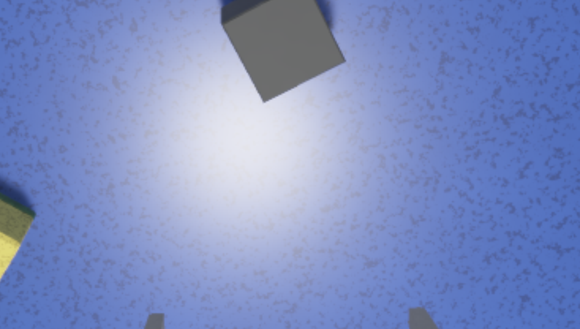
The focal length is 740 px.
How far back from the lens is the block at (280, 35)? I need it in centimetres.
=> 33 centimeters.
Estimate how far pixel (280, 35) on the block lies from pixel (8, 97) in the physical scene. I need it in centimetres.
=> 14.9 centimeters.
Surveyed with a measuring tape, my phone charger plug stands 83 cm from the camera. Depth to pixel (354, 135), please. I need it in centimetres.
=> 39.7 centimeters.
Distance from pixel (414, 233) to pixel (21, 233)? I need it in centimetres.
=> 21 centimeters.
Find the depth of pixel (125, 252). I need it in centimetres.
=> 41 centimeters.
